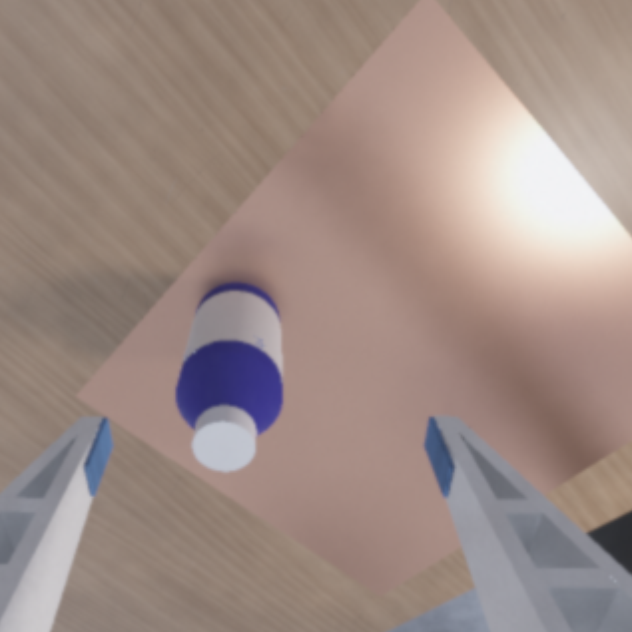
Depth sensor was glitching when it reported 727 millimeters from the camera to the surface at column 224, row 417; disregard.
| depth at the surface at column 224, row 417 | 253 millimeters |
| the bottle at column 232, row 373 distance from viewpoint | 274 millimeters |
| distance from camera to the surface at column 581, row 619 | 77 millimeters |
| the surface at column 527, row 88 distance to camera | 330 millimeters |
